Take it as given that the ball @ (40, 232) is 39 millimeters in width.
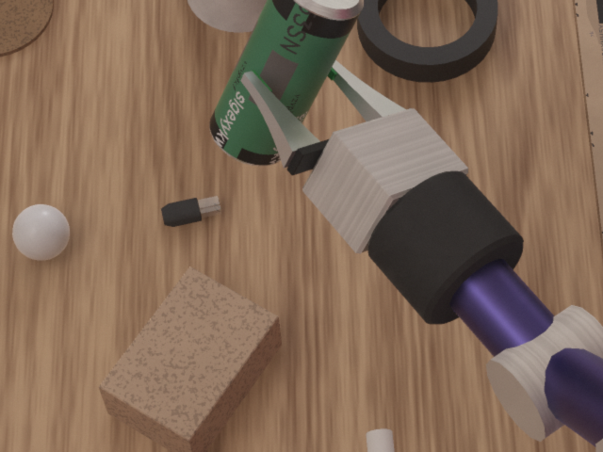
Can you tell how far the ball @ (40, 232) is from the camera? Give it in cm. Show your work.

True size = 3.9 cm (as stated)
Edges: (21, 252), (60, 213)
Size in pixels = √((60 − 21)² + (252 − 213)²) = 55 px
Focal length ≈ 1720 px
Depth = focal length × true size / size in pixels = 1720 × 3.9 / 55 = 122.0 cm
